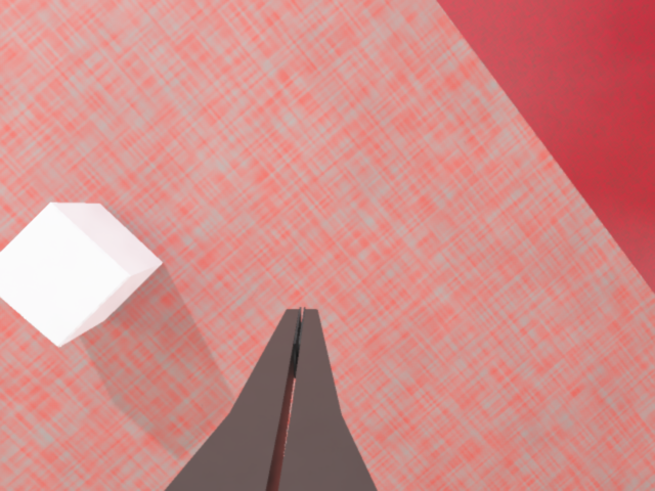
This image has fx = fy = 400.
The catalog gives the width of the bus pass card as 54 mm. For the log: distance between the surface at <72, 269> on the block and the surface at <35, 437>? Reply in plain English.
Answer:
I get 156 mm.
